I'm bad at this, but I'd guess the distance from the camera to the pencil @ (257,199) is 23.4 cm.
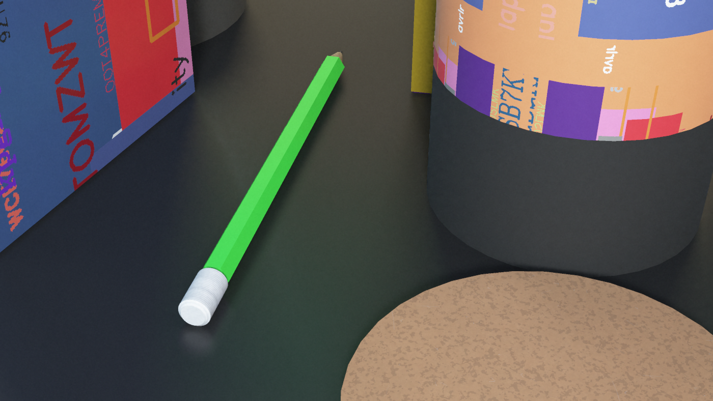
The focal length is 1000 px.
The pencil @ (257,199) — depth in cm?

26.5

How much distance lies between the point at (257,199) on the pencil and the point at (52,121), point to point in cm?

5.8

